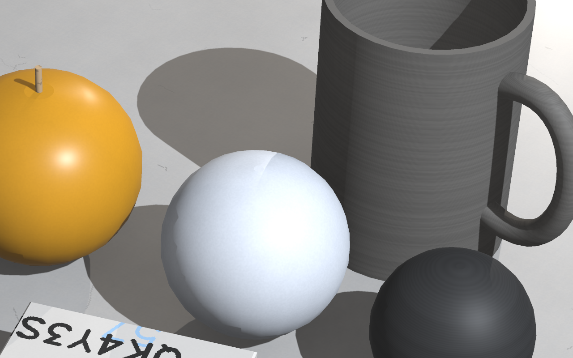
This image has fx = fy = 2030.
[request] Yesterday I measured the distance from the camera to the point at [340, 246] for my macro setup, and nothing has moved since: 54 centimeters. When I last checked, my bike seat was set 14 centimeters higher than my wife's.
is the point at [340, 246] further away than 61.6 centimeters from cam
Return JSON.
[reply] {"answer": false}
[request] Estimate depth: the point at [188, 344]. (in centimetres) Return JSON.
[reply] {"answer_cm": 52.5}
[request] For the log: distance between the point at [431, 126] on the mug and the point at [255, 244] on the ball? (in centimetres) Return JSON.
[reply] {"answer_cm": 6.1}
